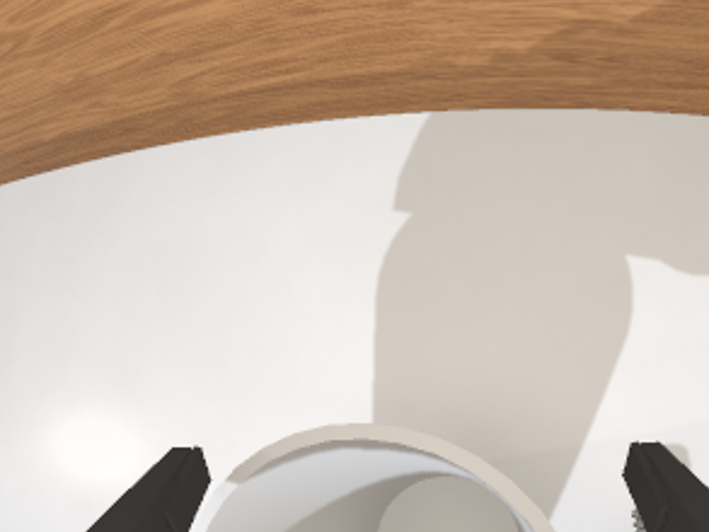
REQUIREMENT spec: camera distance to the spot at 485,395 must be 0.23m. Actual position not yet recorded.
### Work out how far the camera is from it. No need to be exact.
about 0.19m

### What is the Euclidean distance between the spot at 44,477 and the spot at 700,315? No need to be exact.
about 0.32m

